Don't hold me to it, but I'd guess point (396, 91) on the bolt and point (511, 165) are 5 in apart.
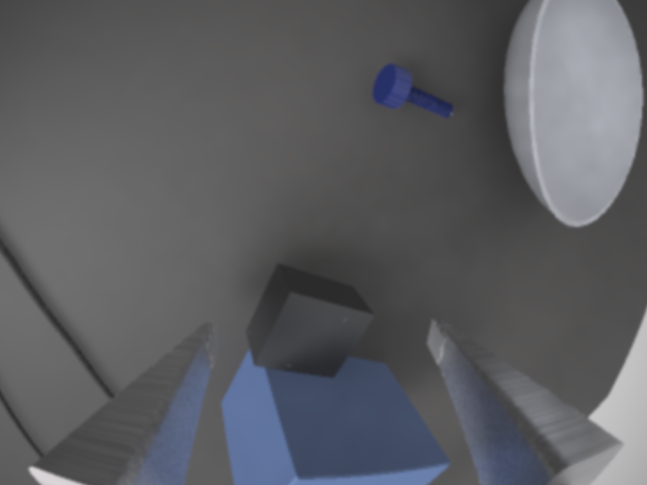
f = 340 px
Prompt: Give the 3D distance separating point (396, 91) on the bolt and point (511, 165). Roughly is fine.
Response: It comes to 4 in.

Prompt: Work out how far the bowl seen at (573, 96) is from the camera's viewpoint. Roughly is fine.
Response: I'd estimate 7 in.

